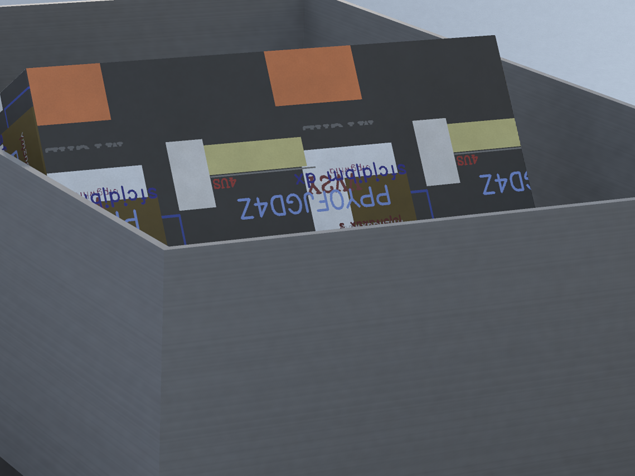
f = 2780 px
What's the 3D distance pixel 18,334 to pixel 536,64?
The distance is about 14.2 ft.
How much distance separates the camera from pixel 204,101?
Depth: 5.1 ft.
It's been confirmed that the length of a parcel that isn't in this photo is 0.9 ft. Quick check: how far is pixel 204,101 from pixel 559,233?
roughly 0.8 ft
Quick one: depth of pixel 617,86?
Its depth is about 18.2 ft.
